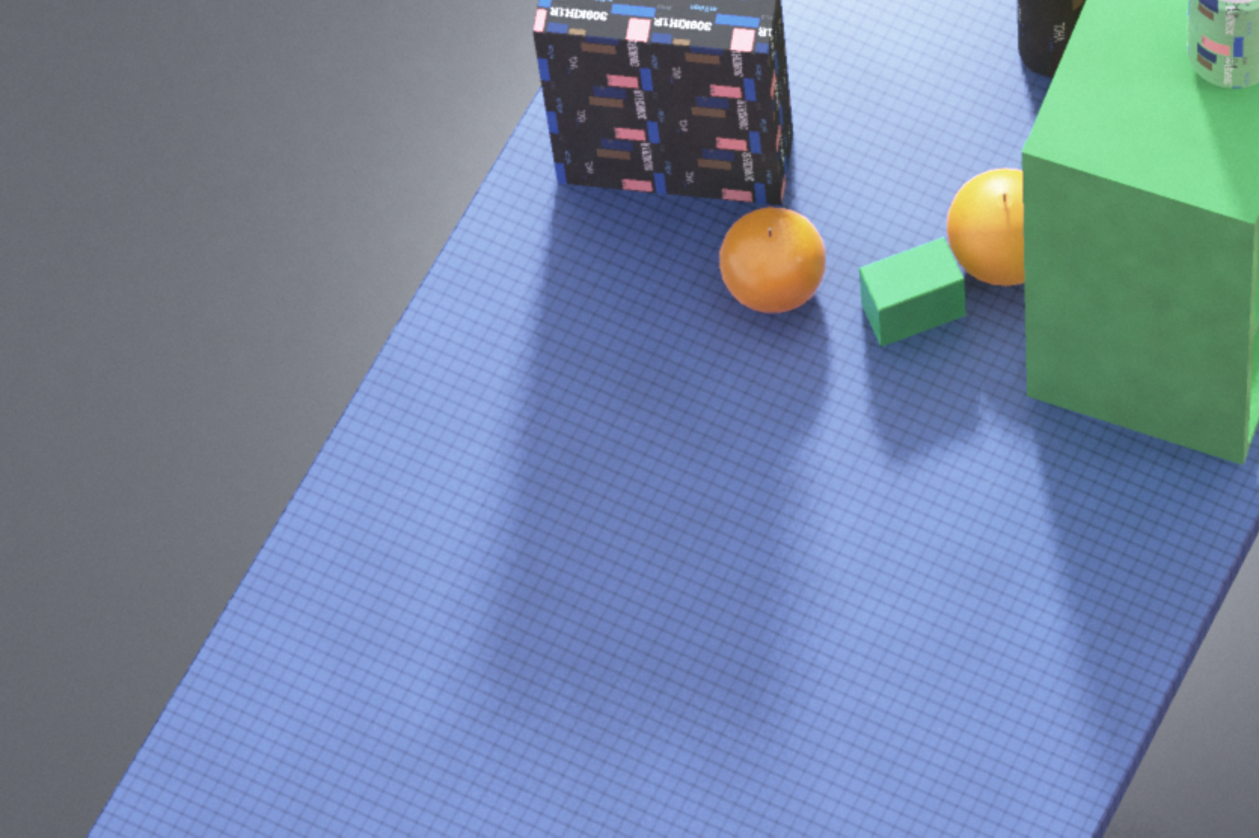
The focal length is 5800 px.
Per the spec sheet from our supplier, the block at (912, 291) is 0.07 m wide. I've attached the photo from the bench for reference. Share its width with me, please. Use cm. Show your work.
Real span = 7.0 cm, as given
So the width is 7.0 cm.
